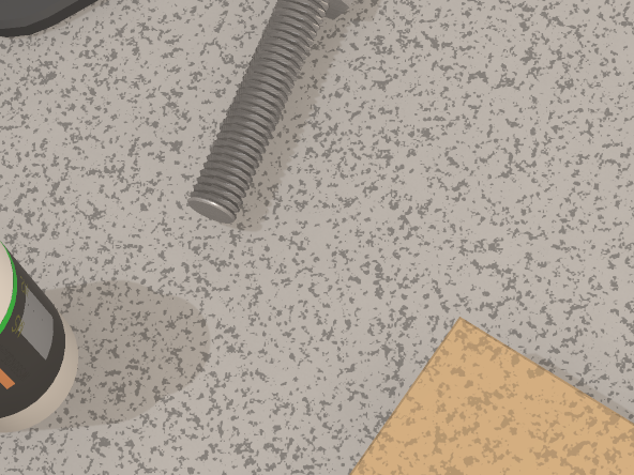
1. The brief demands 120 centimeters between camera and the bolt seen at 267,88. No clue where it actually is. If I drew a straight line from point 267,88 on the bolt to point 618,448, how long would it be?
approx 15.8 centimeters
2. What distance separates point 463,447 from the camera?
Roughly 53.2 centimeters.
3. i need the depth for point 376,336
It's 58.9 centimeters away.
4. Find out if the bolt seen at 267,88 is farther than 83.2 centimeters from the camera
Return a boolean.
False
